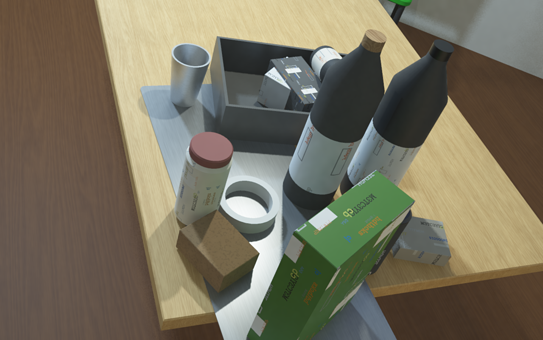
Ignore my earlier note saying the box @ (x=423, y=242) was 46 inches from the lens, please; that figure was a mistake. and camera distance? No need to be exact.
37 inches
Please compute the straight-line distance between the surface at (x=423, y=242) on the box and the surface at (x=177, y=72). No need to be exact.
20 inches
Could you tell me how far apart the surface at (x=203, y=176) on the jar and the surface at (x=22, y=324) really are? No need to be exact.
43 inches
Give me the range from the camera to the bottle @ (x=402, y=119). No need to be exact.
34 inches
